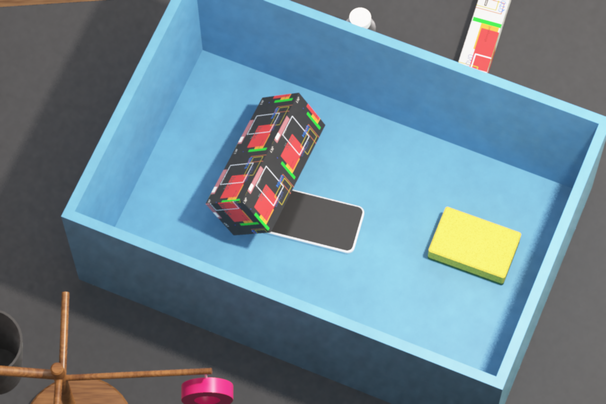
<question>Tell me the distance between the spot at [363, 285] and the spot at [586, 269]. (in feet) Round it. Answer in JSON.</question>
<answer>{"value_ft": 1}</answer>
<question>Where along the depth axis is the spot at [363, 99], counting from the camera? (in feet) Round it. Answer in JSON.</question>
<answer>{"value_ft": 10}</answer>
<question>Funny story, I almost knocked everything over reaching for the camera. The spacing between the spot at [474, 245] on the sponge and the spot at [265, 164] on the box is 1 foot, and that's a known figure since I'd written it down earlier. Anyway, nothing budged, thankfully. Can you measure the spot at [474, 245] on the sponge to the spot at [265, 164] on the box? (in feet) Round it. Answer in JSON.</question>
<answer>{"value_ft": 1}</answer>
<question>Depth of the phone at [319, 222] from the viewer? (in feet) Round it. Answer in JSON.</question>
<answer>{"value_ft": 10}</answer>
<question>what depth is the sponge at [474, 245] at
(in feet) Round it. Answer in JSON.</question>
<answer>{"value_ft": 9}</answer>
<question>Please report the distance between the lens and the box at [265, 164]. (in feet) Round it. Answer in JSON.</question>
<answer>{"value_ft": 9}</answer>
